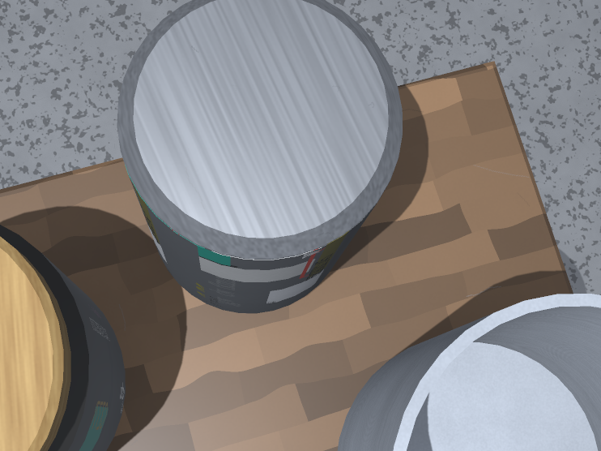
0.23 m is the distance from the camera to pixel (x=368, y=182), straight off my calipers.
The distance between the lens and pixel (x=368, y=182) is 0.23 m.
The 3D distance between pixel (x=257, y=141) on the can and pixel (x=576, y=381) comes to 0.161 m.
